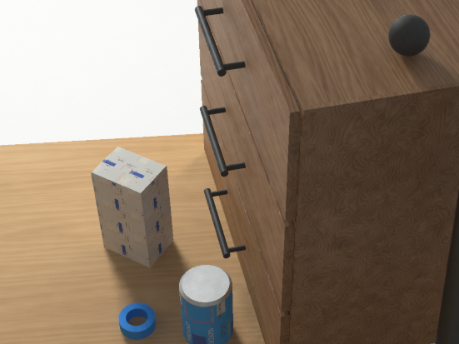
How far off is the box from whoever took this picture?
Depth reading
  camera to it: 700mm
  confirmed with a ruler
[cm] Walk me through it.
Depth = 70.0 cm (your figure)
There's nothing to calculate: the depth is 70.0 cm.
